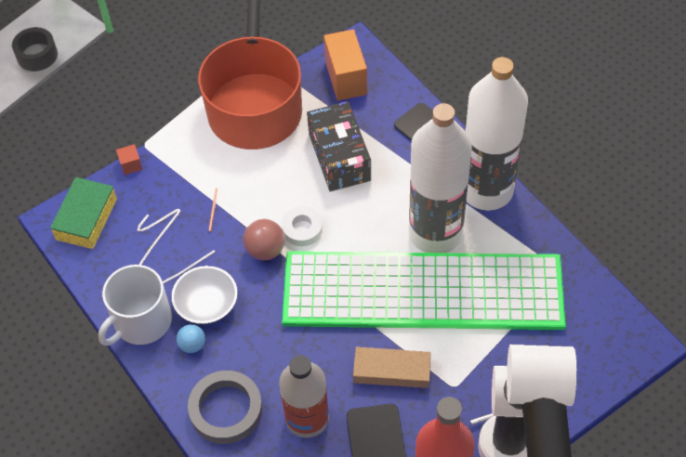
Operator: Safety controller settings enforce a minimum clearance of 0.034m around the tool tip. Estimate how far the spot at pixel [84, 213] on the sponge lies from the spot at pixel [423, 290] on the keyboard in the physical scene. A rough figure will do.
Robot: about 0.6m
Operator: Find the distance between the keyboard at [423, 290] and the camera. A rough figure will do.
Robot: about 1.9m
